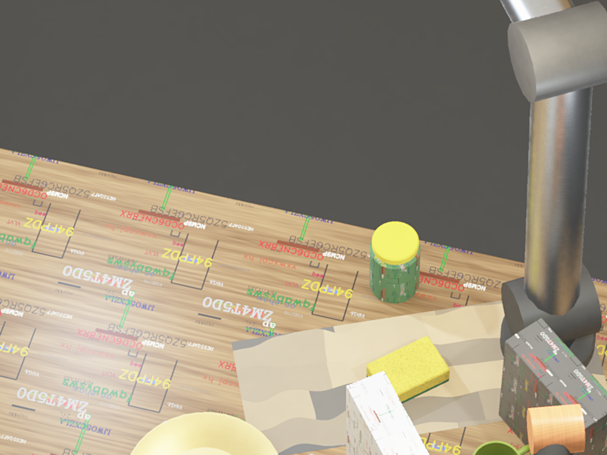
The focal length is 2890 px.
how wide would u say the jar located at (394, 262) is About 0.07 m
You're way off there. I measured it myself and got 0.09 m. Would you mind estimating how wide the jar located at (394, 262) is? 0.09 m
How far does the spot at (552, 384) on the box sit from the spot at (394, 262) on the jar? About 0.43 m
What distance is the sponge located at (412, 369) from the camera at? About 5.14 m
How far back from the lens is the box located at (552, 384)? About 4.88 m
